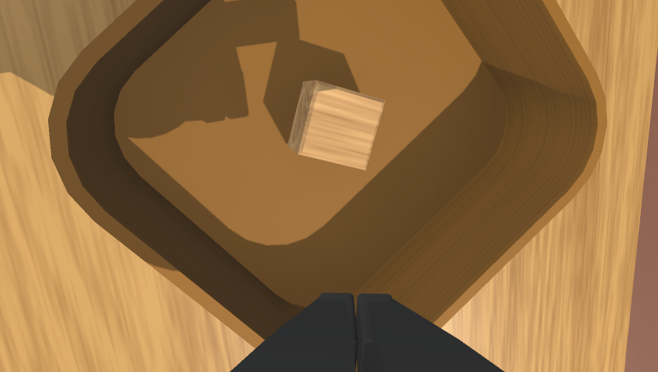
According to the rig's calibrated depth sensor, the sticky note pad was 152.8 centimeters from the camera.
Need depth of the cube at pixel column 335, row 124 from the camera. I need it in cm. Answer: 15.7cm
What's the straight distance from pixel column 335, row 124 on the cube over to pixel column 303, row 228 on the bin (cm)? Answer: 5.8cm
